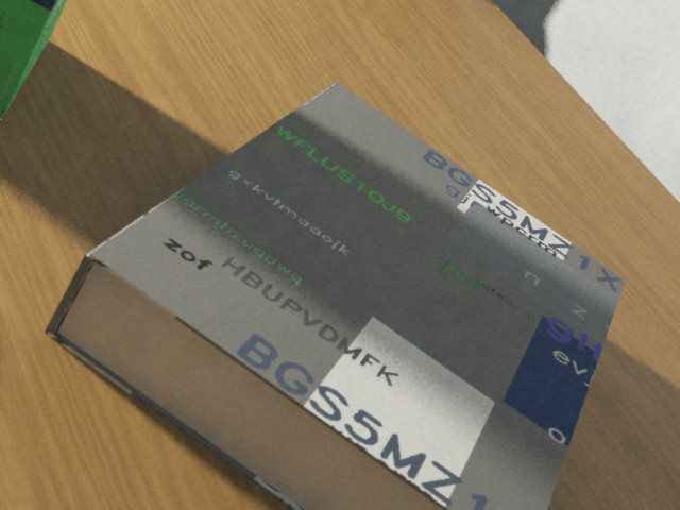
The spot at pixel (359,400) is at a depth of 32 cm.
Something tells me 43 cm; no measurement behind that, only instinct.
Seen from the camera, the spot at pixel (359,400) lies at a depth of 32 cm.
